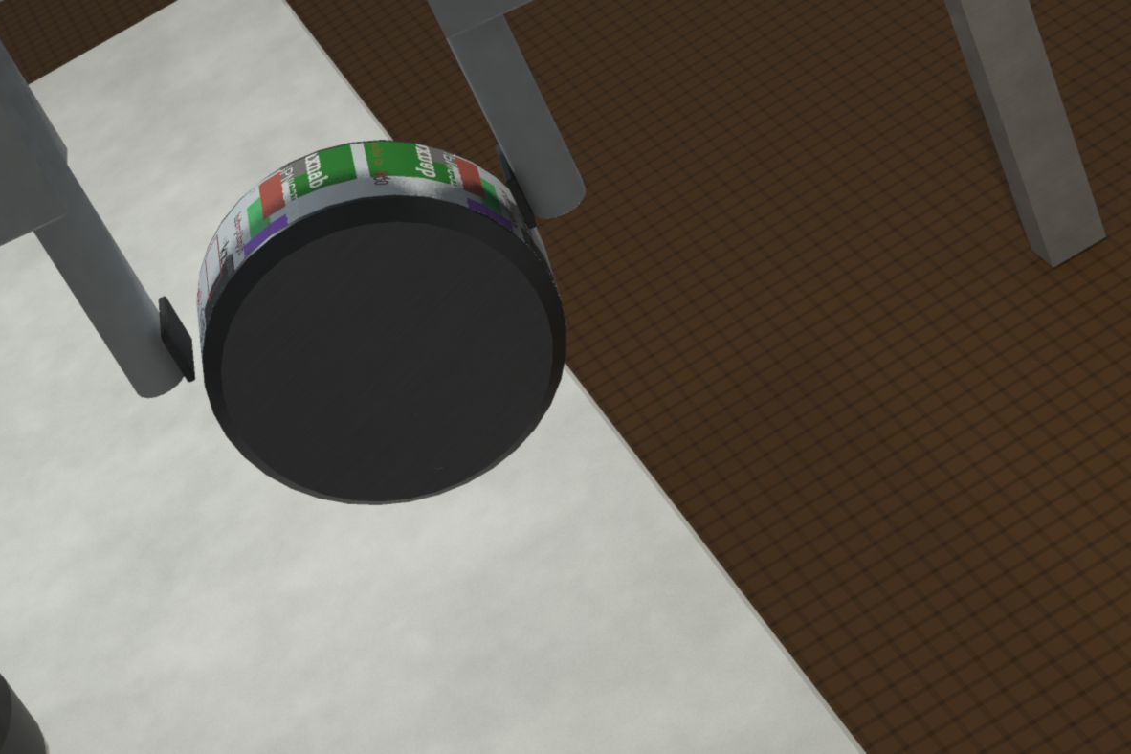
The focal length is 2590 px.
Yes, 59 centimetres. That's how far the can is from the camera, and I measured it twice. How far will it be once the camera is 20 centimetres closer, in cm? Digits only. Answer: 39
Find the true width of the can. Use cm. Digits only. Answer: 8.3
